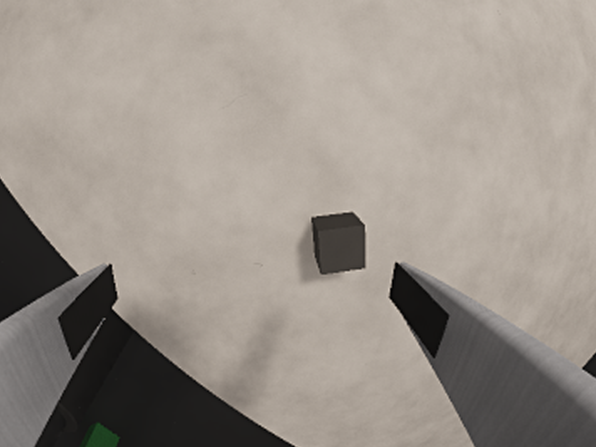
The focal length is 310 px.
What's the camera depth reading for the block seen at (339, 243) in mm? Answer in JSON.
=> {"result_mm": 205}
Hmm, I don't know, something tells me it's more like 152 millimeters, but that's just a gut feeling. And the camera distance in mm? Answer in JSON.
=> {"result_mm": 205}
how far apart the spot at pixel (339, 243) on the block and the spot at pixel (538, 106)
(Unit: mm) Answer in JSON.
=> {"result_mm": 236}
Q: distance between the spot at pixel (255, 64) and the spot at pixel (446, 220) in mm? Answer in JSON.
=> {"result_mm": 192}
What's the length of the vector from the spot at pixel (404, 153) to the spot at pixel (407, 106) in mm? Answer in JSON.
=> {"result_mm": 35}
